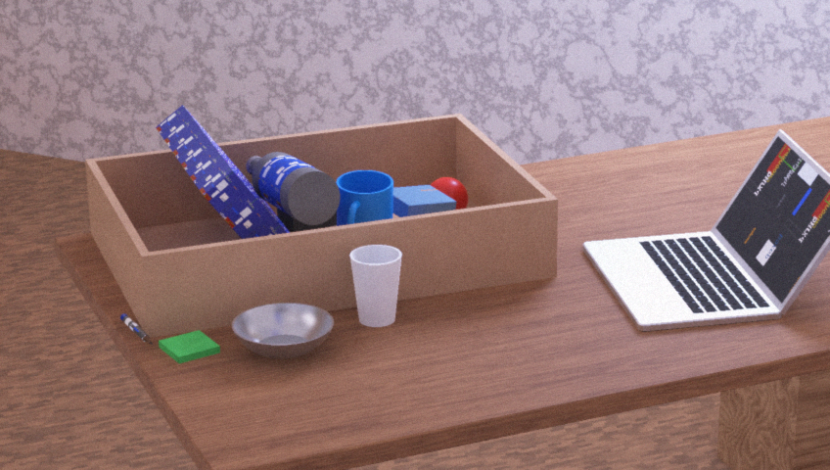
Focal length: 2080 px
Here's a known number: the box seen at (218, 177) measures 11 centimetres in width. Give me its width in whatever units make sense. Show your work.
True size ≈ 11.0 cm (from the question)
No estimate is needed, so the answer is 11.0 cm.
